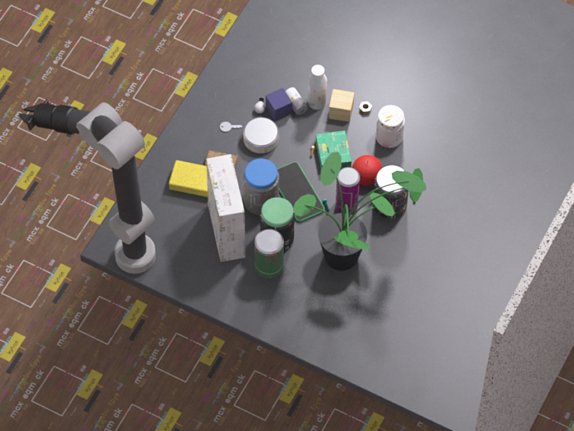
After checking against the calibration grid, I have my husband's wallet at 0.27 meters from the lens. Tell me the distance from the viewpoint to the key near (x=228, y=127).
Roughly 5.37 meters.

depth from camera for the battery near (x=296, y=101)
I'd say 5.38 meters.

